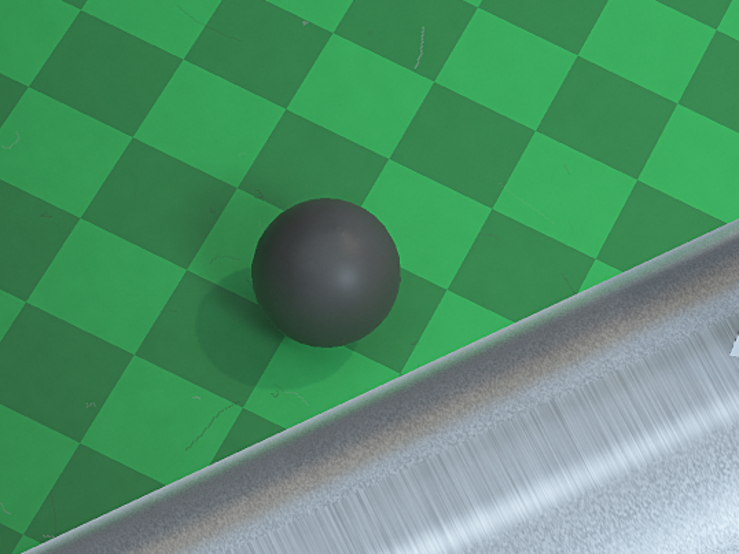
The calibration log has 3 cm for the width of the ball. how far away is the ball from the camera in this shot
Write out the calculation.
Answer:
Actual size = 3.0 cm (your figure)
Edges: (252, 272), (400, 272)
Size in pixels = 400 - 252 = 148 px
Focal length ≈ 3740 px
Depth = focal length · actual size / size in pixels = 3740 · 3.0 / 148 = 75.8 cm
